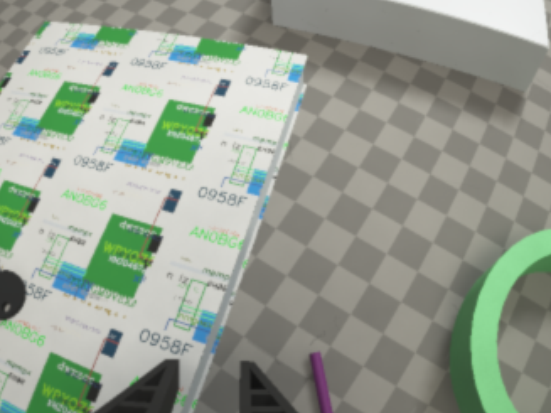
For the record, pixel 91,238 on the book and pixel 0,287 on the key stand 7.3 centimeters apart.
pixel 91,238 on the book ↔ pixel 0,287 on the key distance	7.3 centimeters
